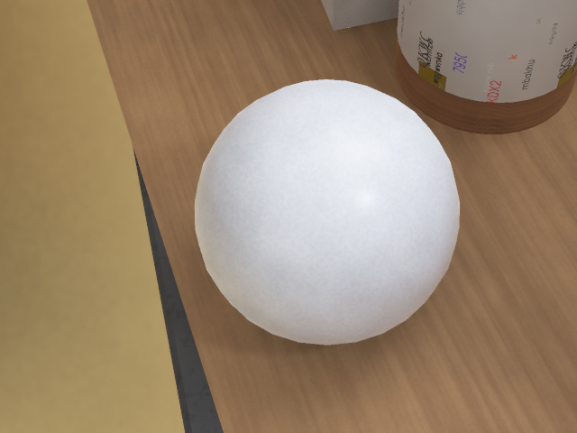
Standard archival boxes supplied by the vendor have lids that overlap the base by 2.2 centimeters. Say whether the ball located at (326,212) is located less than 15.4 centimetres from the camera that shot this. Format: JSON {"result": false}
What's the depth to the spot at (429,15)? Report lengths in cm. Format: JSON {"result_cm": 25.2}
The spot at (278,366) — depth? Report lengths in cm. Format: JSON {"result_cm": 23.5}
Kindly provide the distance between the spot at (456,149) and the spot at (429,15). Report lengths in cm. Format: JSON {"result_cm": 4.5}
